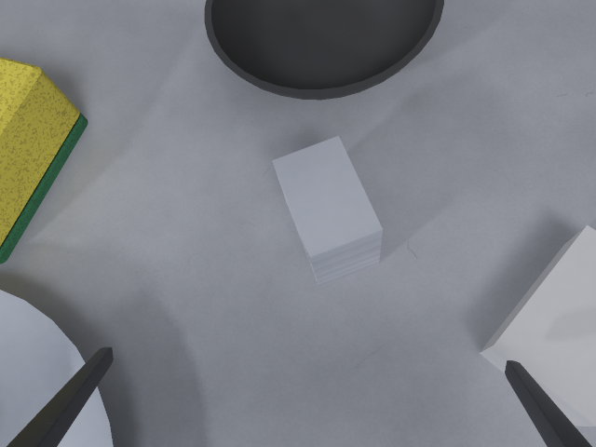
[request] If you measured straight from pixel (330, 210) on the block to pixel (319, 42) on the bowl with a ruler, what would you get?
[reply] About 10.1 cm apart.
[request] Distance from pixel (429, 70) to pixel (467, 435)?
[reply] Roughly 14.3 cm.
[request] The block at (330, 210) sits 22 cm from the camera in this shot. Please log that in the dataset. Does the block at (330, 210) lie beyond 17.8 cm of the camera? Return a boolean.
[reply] True
